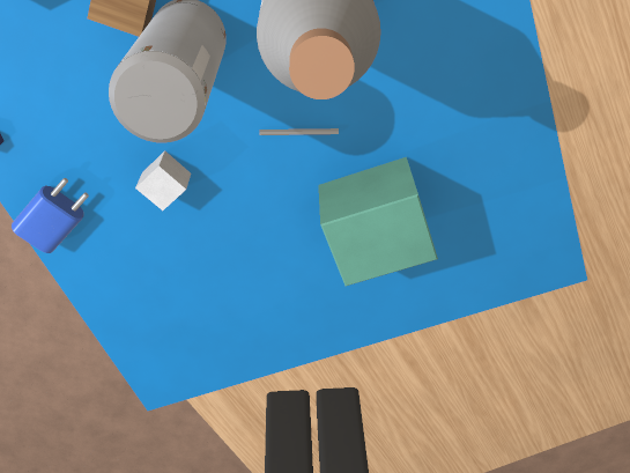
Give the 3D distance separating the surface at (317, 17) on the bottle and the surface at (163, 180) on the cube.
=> 9.1 in
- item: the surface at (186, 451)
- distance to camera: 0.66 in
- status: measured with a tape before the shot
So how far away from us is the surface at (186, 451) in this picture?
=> 0.66 in can't be right. It looks like about 71.8 in.
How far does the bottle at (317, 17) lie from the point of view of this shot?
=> 12.8 in
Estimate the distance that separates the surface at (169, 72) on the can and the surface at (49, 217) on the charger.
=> 9.1 in
